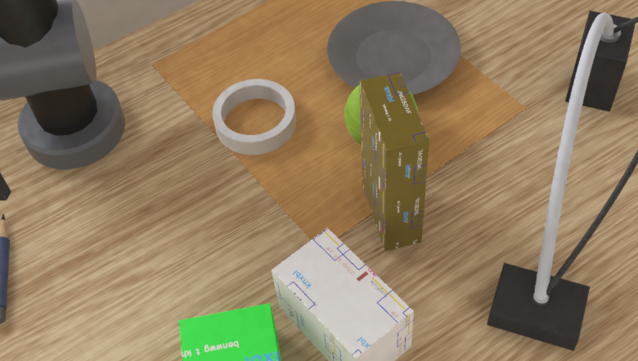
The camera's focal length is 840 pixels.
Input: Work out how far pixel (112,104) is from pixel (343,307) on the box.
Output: The 3D distance between pixel (343,307) on the box and pixel (112,104) comes to 39.8 cm.
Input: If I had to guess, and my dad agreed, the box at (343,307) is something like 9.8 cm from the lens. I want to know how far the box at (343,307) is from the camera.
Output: Measured from the camera, the box at (343,307) is 75.8 cm away.
